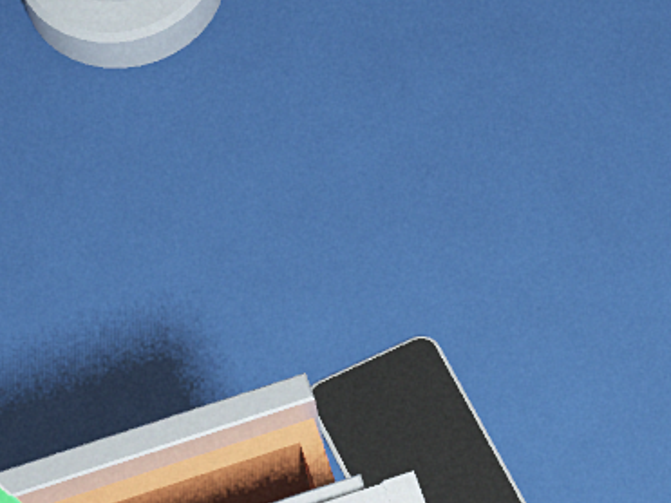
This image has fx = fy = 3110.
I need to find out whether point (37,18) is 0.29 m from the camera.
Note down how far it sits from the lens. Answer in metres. 1.74
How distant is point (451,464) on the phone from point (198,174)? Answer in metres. 0.23
